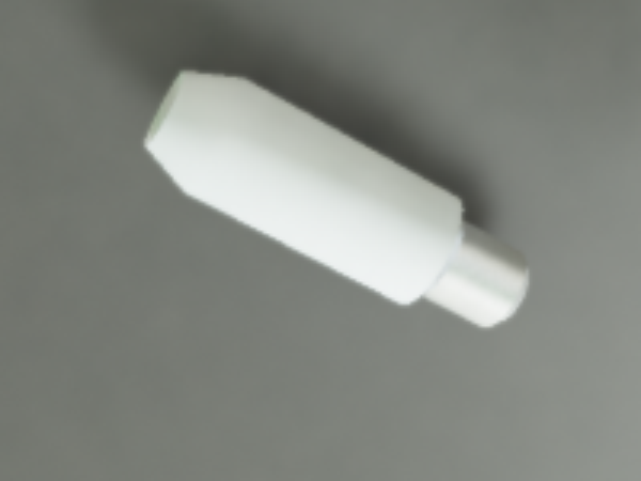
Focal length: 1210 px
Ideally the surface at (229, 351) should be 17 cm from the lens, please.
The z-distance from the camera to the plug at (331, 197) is 15.1 cm.
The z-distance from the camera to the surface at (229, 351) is 18.8 cm.
